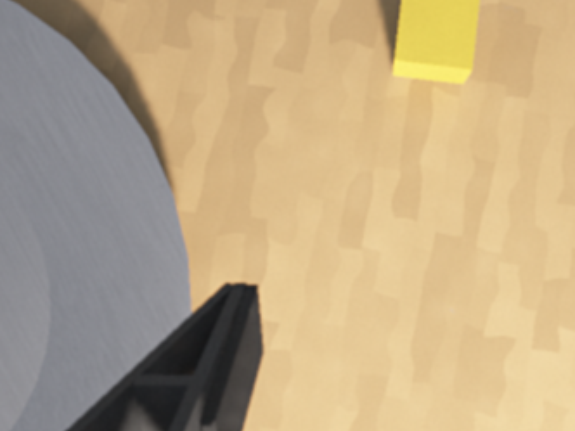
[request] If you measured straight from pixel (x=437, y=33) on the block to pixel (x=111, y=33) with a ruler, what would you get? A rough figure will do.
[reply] In the real scene, pixel (x=437, y=33) on the block and pixel (x=111, y=33) are separated by 13 cm, point to point.
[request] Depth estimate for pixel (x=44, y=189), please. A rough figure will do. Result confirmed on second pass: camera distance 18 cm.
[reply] The depth of pixel (x=44, y=189) is 18 cm.
